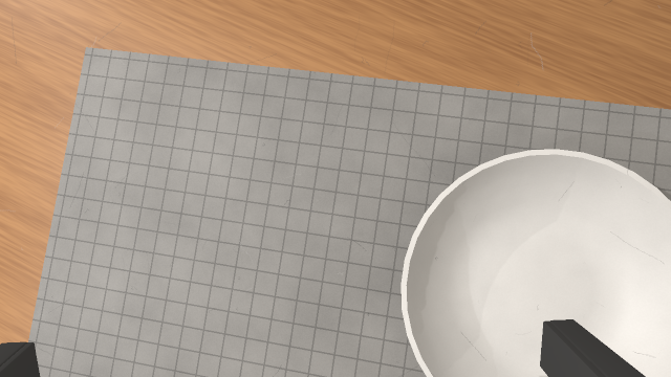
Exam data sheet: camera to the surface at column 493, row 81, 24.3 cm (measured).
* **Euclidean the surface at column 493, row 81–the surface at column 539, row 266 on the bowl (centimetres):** 9.8
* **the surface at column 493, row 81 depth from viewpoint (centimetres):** 24.3
